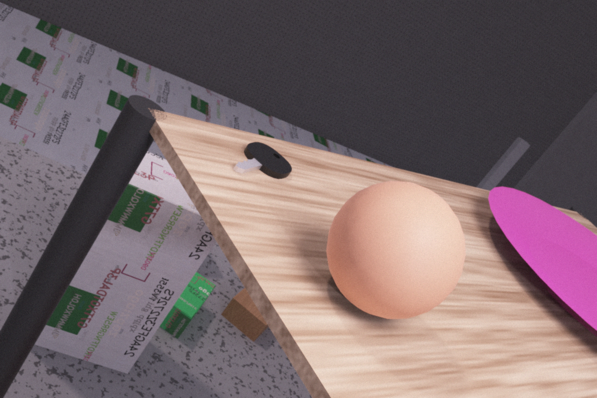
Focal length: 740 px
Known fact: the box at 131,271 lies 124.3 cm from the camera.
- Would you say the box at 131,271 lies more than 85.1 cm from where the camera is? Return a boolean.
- true
